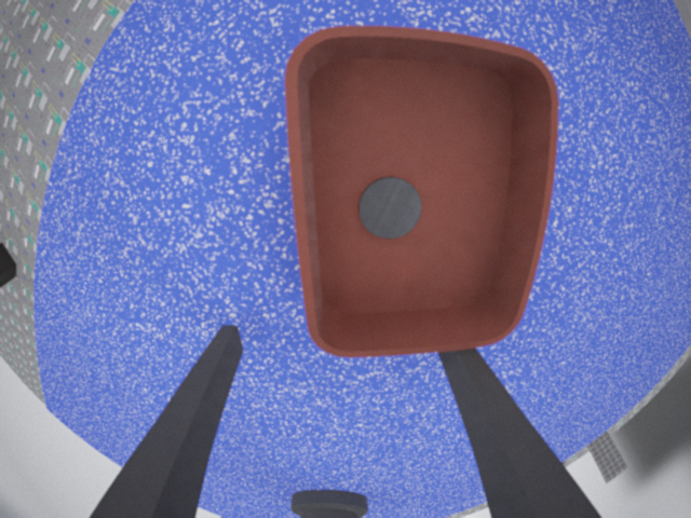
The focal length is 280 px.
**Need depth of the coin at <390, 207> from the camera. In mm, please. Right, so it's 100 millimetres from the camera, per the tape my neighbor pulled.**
100 millimetres

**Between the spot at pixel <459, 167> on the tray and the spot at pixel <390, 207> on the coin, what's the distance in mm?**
approx. 30 millimetres

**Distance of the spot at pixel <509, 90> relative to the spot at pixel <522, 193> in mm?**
approx. 41 millimetres

